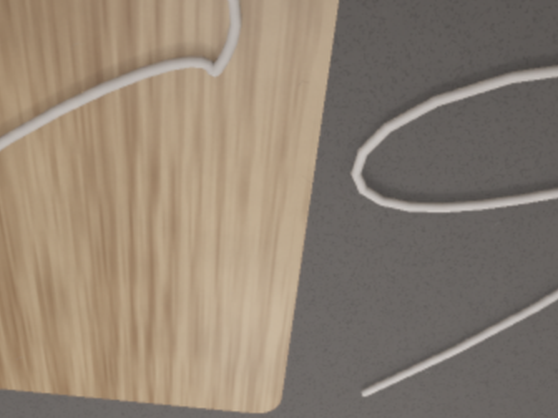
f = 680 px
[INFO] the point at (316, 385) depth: 0.35 meters
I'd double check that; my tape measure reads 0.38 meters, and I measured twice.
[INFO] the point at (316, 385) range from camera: 0.38 meters
